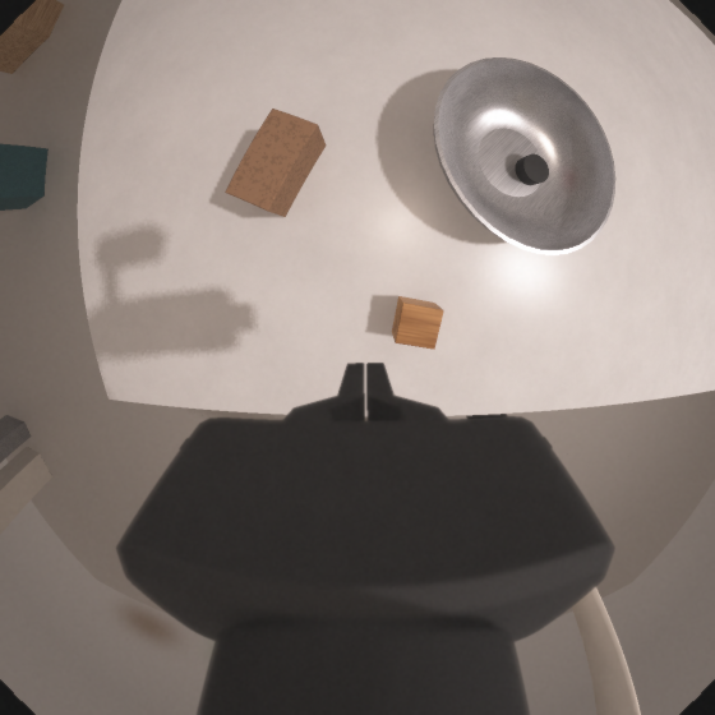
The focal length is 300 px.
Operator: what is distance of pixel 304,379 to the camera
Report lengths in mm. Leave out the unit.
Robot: 277
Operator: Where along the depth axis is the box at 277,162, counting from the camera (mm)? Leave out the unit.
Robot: 166
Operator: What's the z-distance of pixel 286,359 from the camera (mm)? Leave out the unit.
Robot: 270
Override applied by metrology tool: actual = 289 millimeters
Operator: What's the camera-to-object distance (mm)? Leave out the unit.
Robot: 289
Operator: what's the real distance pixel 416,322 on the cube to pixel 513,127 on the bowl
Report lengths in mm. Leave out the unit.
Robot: 217
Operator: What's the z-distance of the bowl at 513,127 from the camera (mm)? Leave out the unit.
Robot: 195
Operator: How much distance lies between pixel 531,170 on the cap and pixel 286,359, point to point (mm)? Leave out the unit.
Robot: 294
